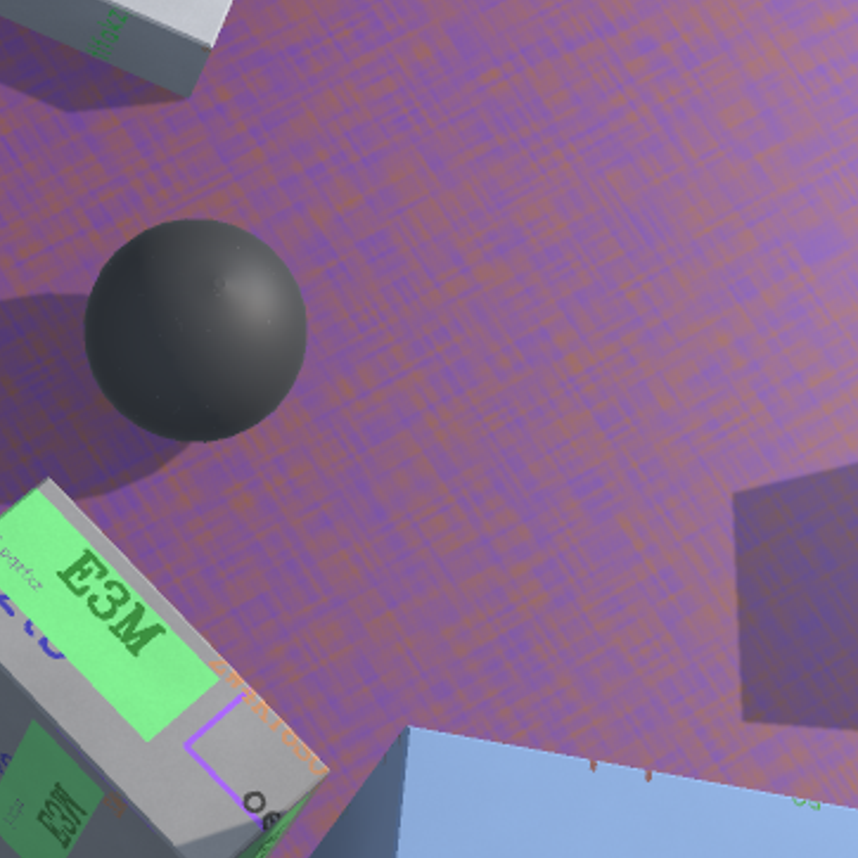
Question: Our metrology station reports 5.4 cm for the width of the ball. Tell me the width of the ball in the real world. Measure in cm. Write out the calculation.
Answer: Actual size: about 5.4 cm (your figure)
There's nothing to calculate: the width is 5.4 cm.
